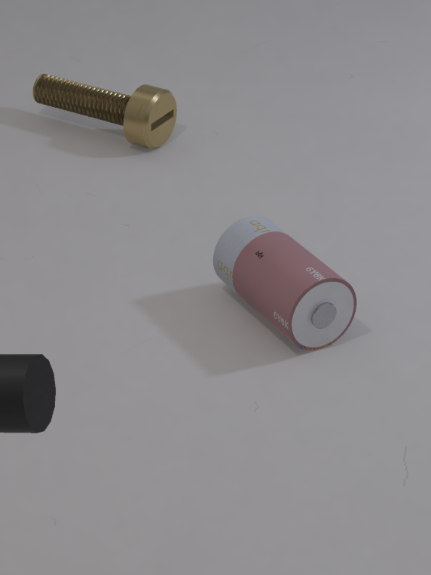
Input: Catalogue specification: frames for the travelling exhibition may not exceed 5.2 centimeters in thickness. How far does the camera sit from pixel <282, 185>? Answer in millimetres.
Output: about 874 millimetres
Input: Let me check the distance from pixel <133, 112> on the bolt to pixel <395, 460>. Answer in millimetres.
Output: about 279 millimetres
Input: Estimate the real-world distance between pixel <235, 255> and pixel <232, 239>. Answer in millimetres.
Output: about 8 millimetres
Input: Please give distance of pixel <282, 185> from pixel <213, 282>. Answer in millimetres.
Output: about 99 millimetres
